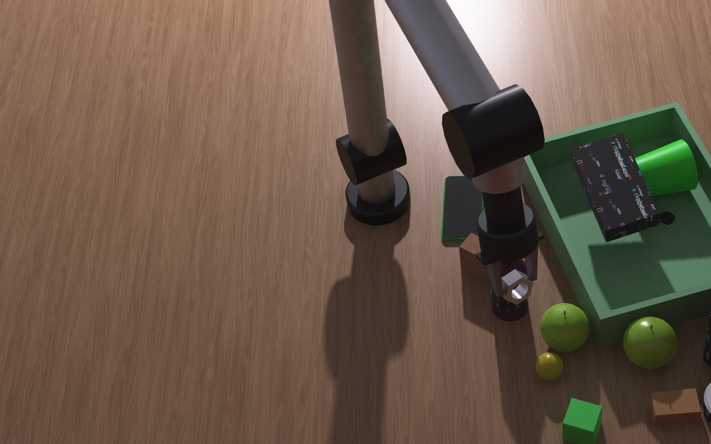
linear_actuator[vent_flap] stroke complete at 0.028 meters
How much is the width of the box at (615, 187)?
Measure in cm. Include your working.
Depth ≈ 218.8 cm
Endpoints: (588, 198), (642, 175)
Apparent size = √((642 - 588)² + (198 - 175)²) = 59 px
Focal length ≈ 1310 px
Actual size = depth · apparent size / focal length = 218.8 · 59 / 1310 = 9.9 cm
